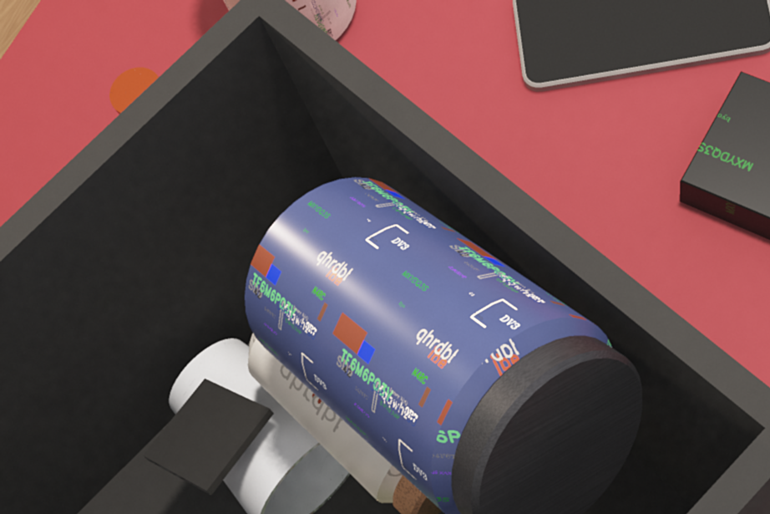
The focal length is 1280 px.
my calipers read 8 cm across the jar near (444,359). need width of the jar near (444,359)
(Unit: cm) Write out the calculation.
True span = 8.0 cm, as given
No estimate is needed, so the answer is 8.0 cm.
